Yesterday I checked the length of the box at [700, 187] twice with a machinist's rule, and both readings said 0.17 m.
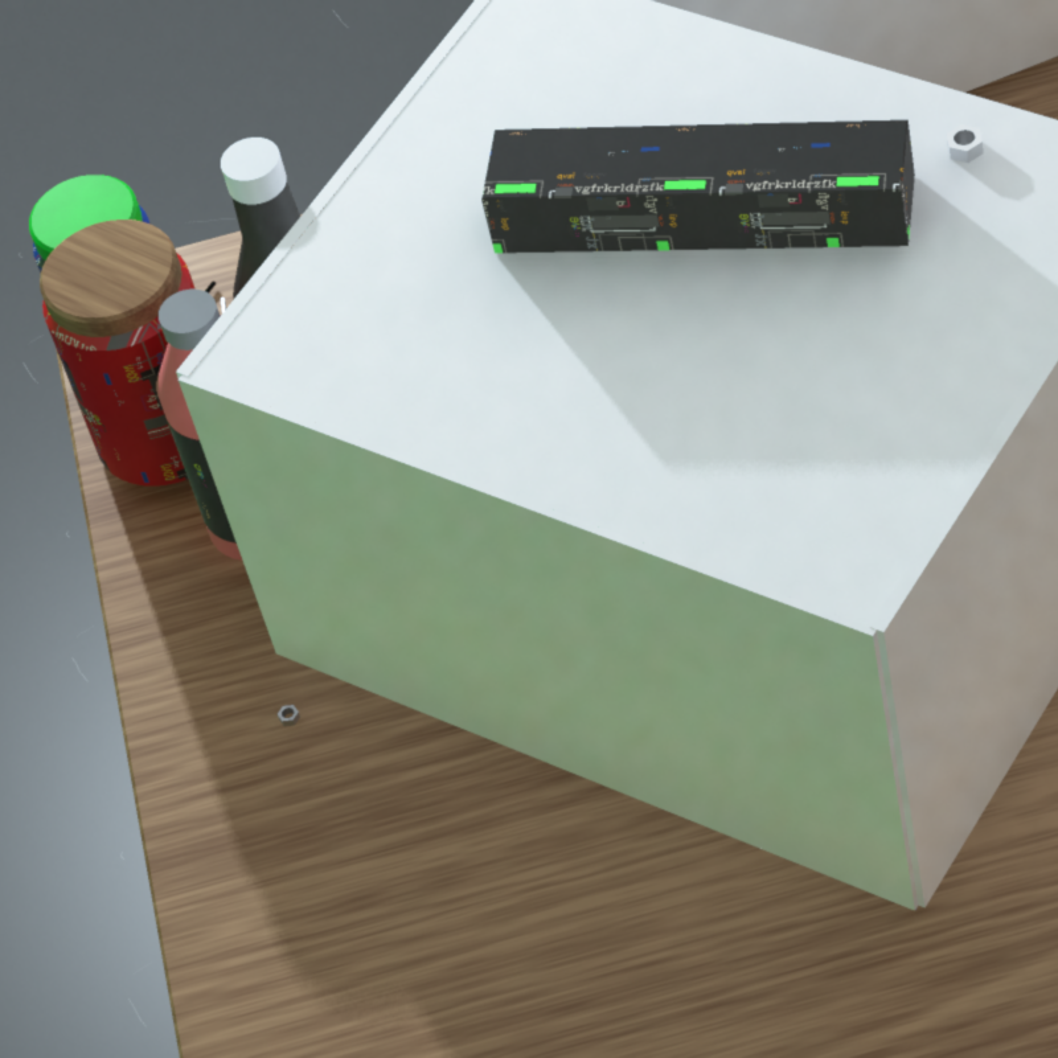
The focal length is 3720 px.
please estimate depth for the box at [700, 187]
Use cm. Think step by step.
Actual size = 17.0 cm (given)
Edges: (483, 192), (912, 182)
Size in the image = √((912 − 483)² + (192 − 182)²) = 429 px
Depth = focal length × actual size / size in the image = 3720 × 17.0 / 429 = 147.4 cm
